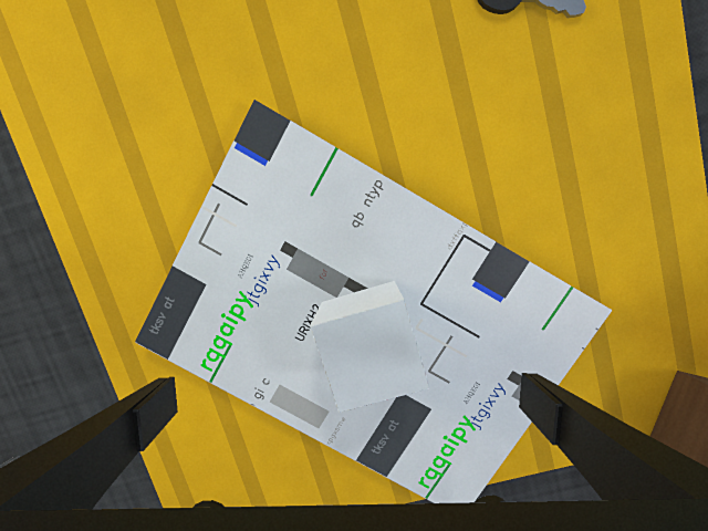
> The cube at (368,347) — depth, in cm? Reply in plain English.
Seen from the camera, the cube at (368,347) lies at a depth of 13.3cm.
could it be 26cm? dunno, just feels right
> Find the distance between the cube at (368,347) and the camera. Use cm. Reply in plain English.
The distance from the camera to the cube at (368,347) is 13.3cm.
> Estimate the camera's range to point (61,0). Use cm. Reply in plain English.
Point (61,0) is at a depth of 16.6cm.
